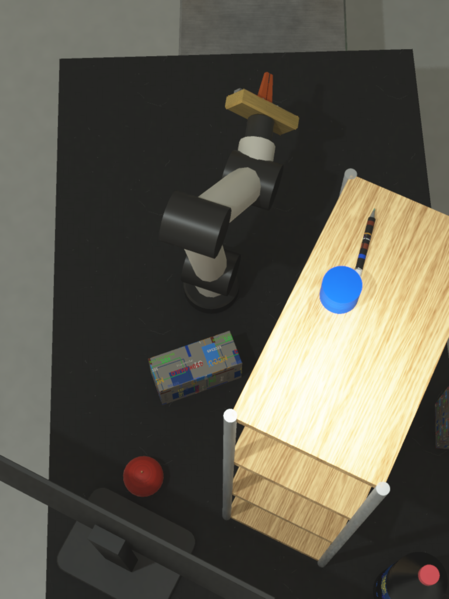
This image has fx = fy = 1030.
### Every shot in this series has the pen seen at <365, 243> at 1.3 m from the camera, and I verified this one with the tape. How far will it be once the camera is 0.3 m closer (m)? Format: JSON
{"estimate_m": 1}

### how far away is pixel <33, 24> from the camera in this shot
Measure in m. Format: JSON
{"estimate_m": 3.3}

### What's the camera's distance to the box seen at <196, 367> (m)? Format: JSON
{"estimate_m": 2}

